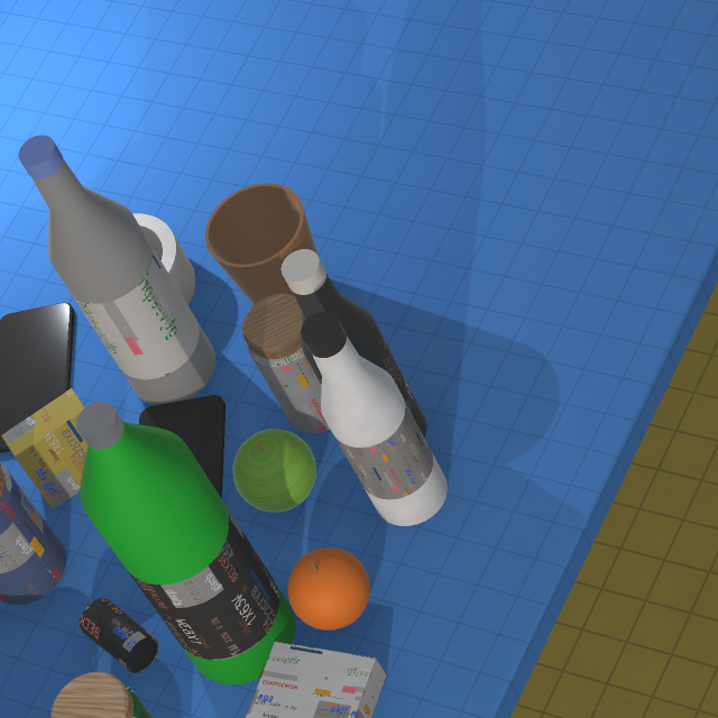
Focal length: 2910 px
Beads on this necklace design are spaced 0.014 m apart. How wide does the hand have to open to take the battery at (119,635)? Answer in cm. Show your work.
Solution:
Depth ≈ 228.6 cm
Opposite edges: (105, 651), (132, 619)
Apparent size = √((132 − 105)² + (651 − 619)²) = 42 px
Actual size = depth × apparent size ÷ focal length = 228.6 × 42 ÷ 2910 = 3.3 cm
